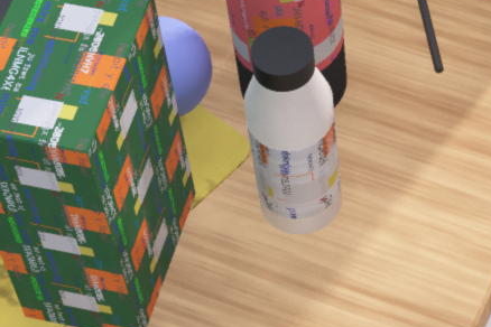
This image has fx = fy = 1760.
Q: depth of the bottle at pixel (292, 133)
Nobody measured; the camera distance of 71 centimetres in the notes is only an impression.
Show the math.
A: True span ≈ 4.2 cm
Endpoints: (249, 134), (334, 125)
Span in the image = √((334 − 249)² + (134 − 125)²) = 85 px
Distance from the camera = focal length × true span ÷ span in the image = 1760 × 4.2 ÷ 85 = 87.0 cm
